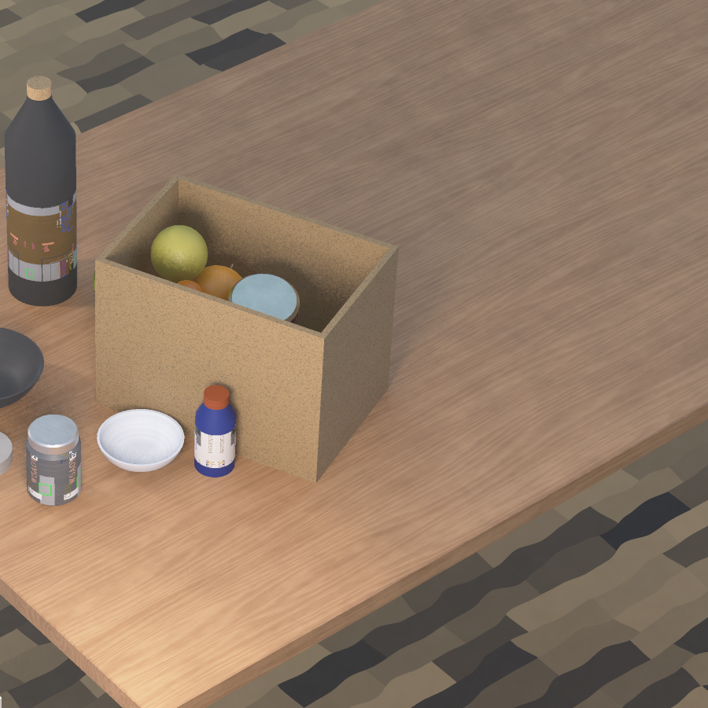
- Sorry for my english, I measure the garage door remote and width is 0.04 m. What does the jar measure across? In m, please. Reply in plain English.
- Looks like 0.06 m.
